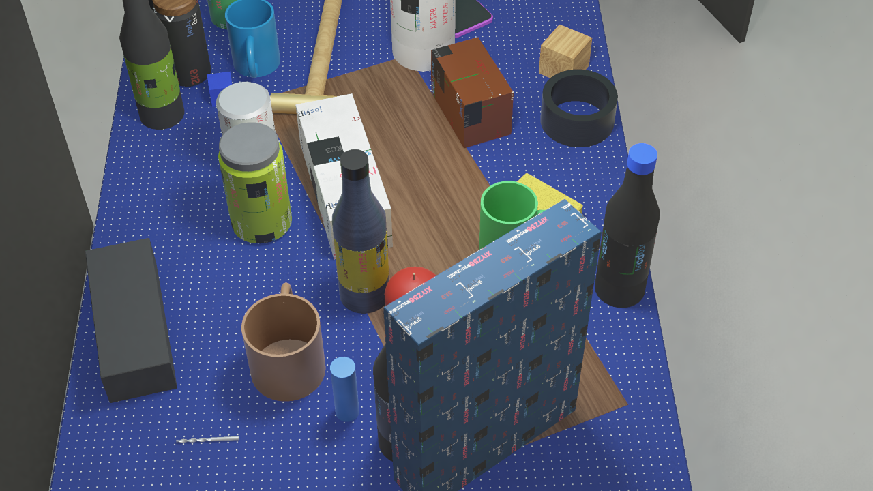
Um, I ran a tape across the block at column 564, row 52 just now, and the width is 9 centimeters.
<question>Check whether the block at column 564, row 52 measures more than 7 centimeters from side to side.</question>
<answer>Yes</answer>
